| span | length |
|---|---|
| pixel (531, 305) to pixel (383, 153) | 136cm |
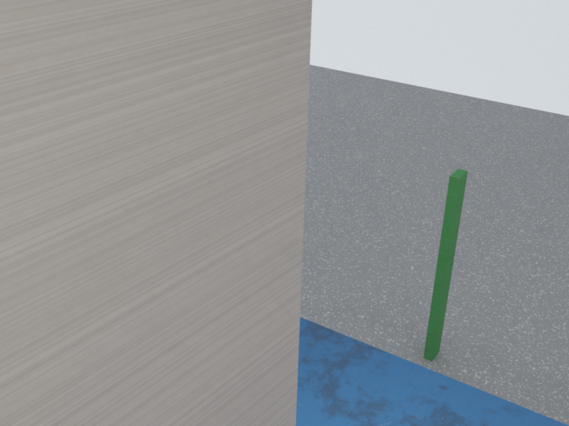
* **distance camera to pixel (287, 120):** 29.7cm
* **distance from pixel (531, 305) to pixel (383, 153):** 136cm
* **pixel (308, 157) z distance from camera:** 356.6cm
